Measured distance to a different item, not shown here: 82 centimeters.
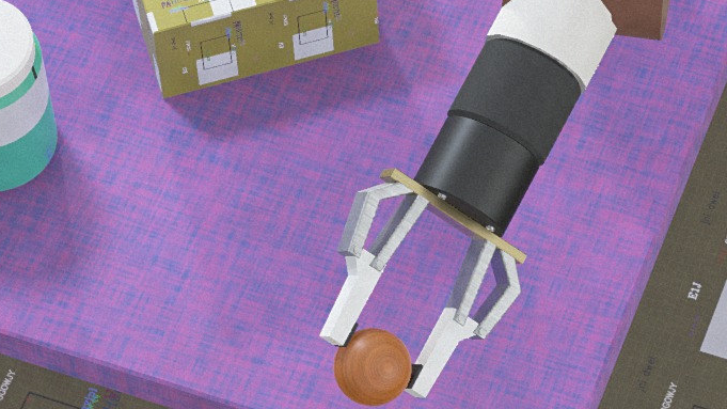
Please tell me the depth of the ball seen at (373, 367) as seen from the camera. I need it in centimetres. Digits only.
184
